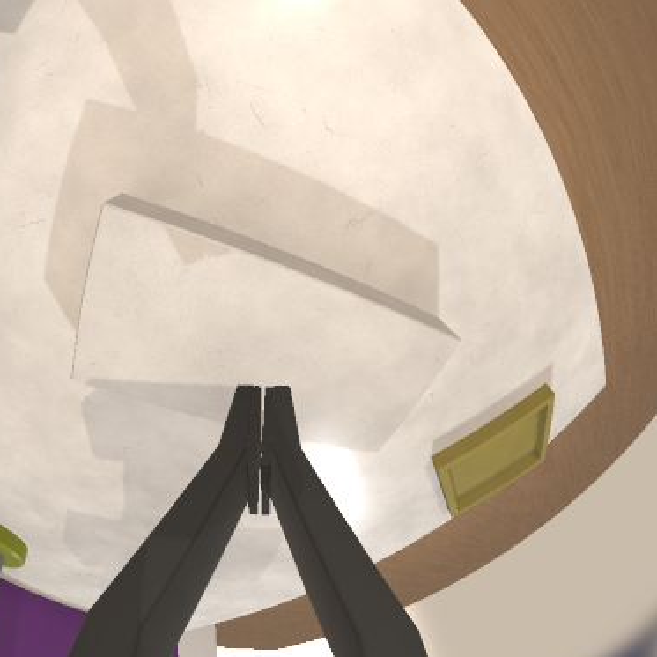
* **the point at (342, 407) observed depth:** 149 millimeters
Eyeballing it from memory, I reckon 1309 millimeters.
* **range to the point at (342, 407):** 149 millimeters
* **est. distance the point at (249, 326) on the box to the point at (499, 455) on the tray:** 241 millimeters
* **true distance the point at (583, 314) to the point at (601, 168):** 1349 millimeters
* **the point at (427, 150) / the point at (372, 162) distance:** 25 millimeters
